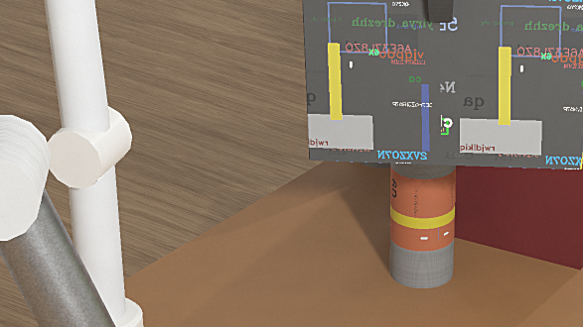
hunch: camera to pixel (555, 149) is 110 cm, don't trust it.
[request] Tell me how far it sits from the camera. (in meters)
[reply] 1.26
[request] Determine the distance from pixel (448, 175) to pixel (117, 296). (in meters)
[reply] 0.32
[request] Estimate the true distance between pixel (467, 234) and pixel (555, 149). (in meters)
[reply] 0.43
